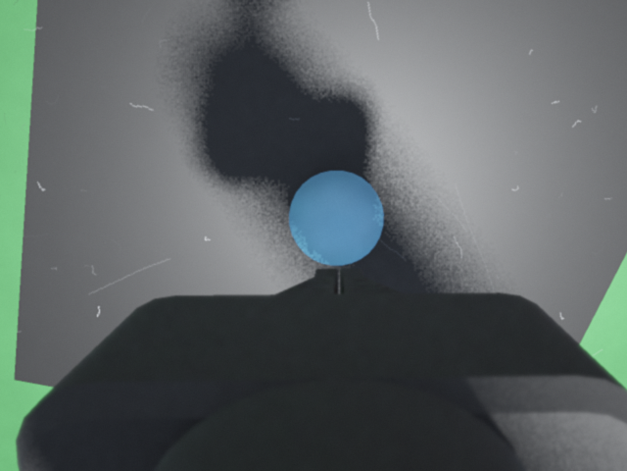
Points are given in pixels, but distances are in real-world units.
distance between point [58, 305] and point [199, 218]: 119 mm
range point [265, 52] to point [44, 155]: 151 mm
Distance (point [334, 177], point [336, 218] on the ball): 26 mm
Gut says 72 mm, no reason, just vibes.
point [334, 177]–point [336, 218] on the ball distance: 26 mm
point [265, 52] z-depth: 248 mm
